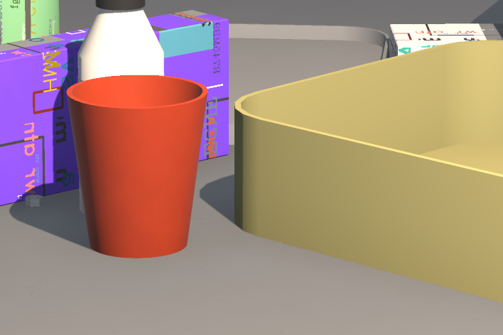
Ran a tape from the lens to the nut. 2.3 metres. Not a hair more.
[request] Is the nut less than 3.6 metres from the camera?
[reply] Yes
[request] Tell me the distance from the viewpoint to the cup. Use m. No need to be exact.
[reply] 2.1
